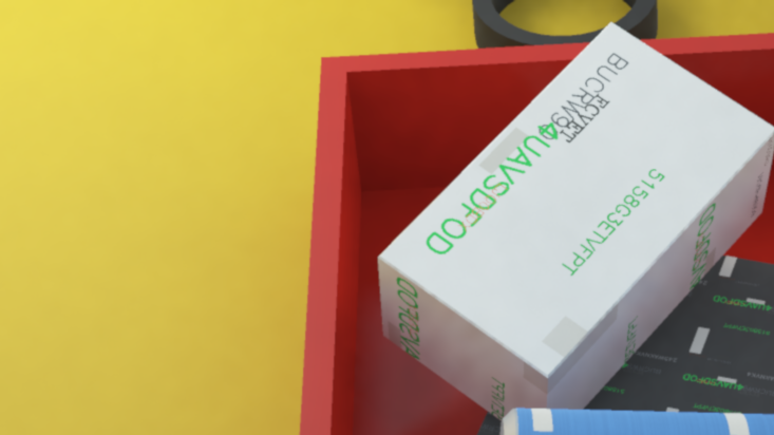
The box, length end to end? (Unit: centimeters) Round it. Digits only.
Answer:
17
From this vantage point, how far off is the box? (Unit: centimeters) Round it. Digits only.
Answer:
96
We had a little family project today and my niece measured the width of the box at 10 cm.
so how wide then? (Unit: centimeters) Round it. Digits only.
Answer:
10
